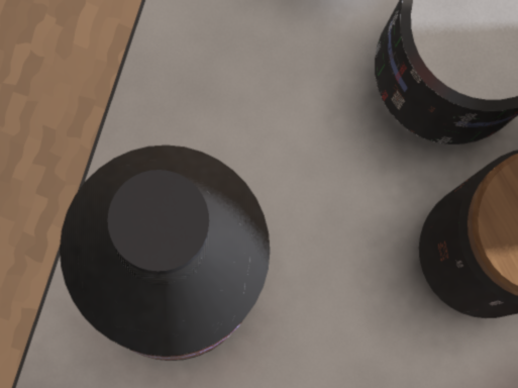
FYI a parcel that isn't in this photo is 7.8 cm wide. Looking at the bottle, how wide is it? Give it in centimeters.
7.5 cm
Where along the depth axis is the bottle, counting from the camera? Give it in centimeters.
51.4 cm
